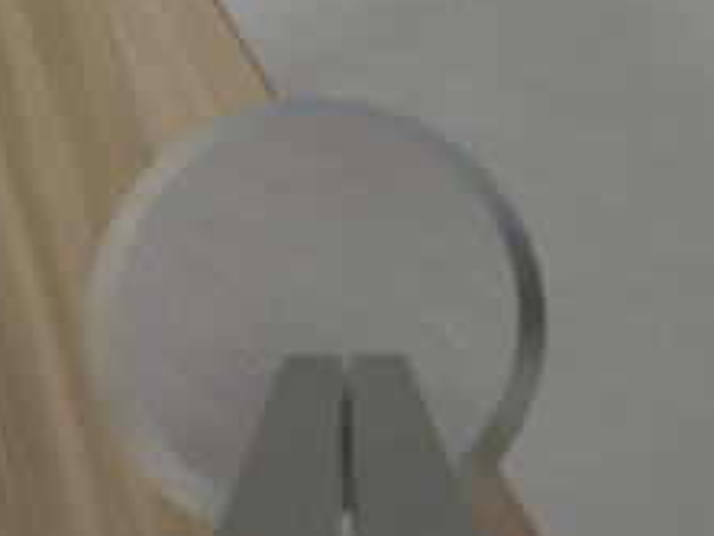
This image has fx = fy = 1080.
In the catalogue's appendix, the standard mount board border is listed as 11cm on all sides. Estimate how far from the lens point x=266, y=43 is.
110.5cm.
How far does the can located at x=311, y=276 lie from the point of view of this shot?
12.2cm.
